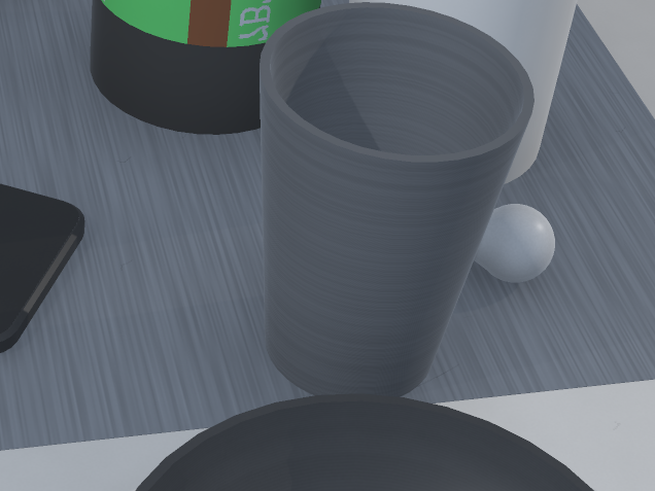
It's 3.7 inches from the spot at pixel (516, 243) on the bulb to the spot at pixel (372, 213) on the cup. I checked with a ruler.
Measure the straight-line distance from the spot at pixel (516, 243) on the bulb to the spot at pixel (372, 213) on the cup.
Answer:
3.7 inches
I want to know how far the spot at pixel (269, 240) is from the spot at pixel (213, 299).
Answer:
about 2 inches
